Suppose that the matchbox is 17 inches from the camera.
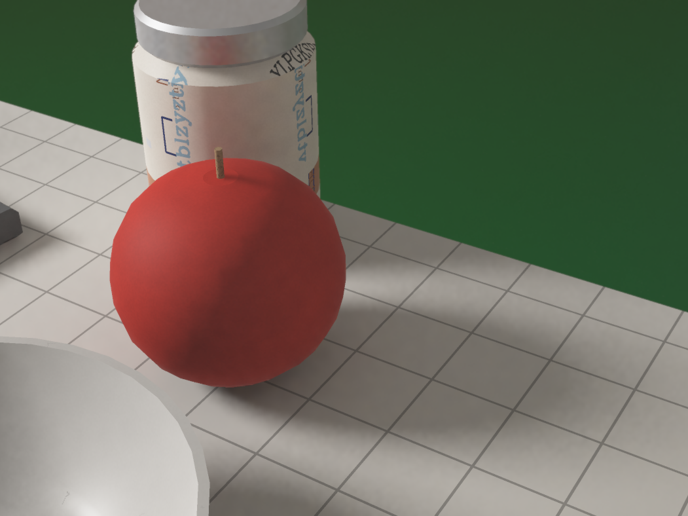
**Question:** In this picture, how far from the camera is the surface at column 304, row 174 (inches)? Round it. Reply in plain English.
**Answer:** Its depth is about 17 inches.

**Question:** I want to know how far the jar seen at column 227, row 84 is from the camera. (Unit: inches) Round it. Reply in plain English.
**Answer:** Looks like 16 inches.

